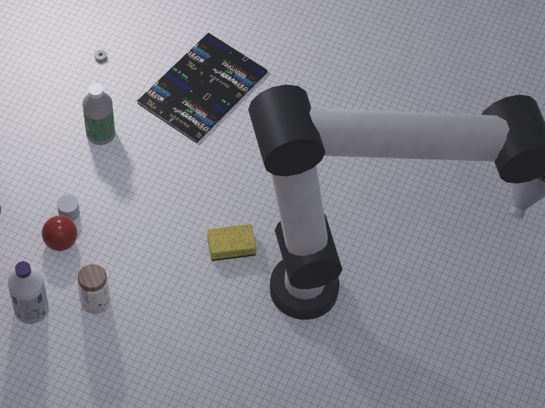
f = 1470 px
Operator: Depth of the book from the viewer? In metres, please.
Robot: 3.24 metres.
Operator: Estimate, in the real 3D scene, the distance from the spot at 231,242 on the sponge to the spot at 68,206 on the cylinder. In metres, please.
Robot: 0.35 metres.
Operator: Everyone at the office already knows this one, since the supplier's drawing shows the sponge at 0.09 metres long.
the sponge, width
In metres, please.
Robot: 0.06 metres.
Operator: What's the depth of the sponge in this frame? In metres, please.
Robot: 2.87 metres.
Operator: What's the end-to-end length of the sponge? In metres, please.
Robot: 0.09 metres.
